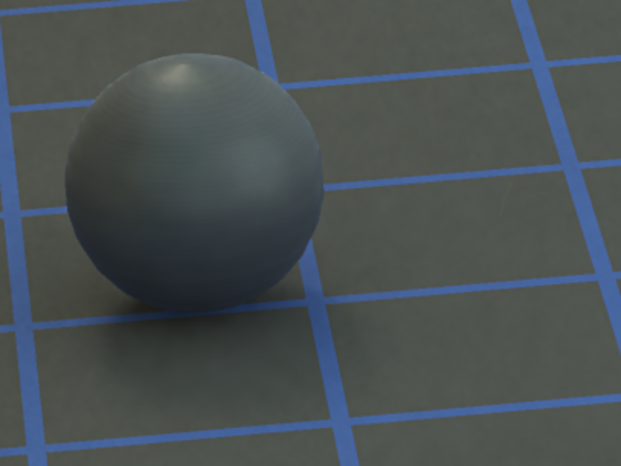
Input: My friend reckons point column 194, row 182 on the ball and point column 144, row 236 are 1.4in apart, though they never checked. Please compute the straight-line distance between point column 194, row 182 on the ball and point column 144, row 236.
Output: About 0.5in.
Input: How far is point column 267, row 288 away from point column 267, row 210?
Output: About 0.7in.
